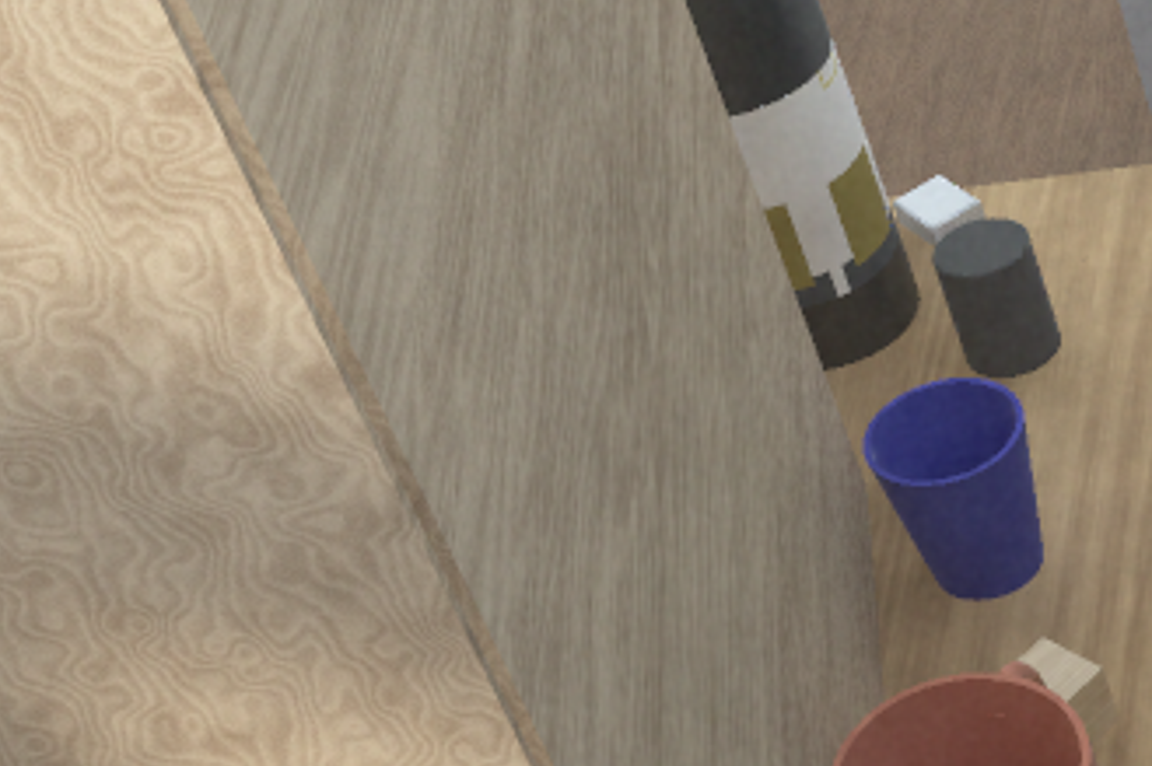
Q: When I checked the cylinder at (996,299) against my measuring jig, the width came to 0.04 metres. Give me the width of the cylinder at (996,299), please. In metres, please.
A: 0.04 metres
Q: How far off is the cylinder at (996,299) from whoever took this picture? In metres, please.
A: 1.12 metres
